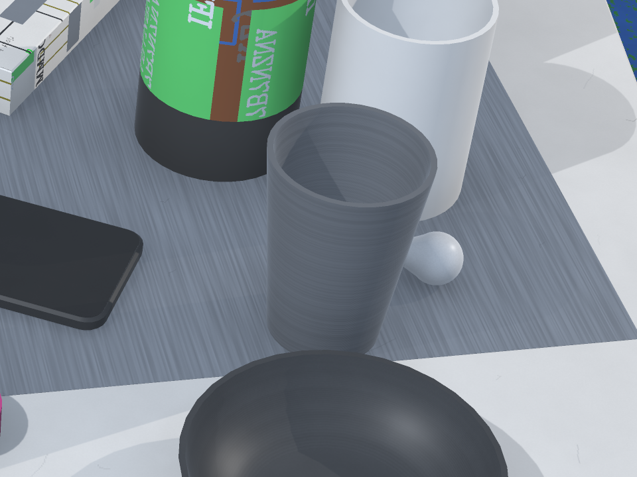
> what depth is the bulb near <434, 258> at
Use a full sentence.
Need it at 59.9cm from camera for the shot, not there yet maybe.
The depth of the bulb near <434, 258> is 113.6cm.
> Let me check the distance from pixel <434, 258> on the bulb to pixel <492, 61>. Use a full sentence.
Measured in 3D, the distance from pixel <434, 258> on the bulb to pixel <492, 61> is 22.2cm.
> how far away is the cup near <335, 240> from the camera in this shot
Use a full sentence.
Along the camera's viewing axis, the cup near <335, 240> is 103.8cm out.
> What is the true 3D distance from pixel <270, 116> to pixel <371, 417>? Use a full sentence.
As the crow flies, pixel <270, 116> to pixel <371, 417> is 20.3cm.
